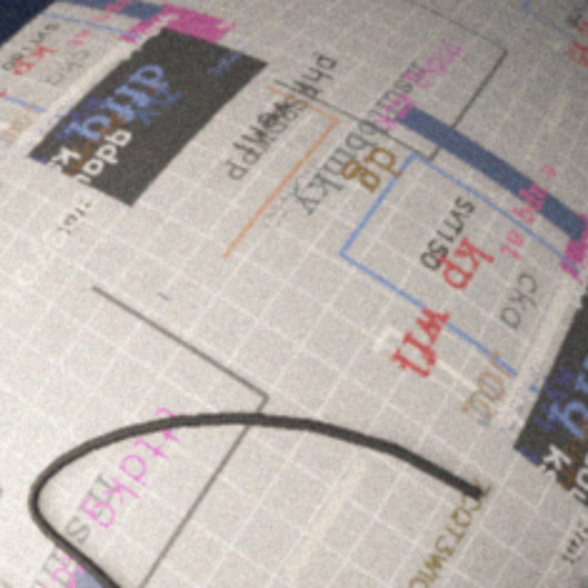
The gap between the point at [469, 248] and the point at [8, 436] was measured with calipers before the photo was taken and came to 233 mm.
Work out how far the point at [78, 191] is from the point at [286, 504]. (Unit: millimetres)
183 mm

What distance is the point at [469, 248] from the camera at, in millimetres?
243 mm

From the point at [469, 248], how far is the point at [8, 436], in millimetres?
233 mm

